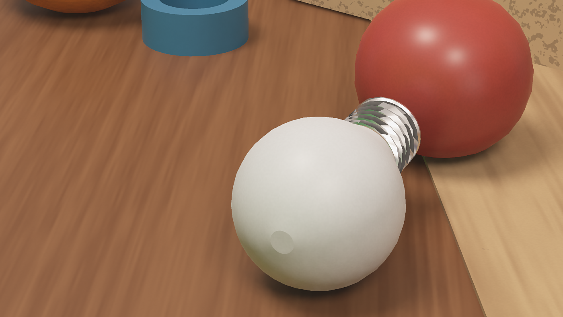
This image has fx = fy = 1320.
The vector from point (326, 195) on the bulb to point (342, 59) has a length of 209 mm.
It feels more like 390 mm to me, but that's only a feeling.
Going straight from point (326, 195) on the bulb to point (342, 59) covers 209 mm.
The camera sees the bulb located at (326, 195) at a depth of 370 mm.
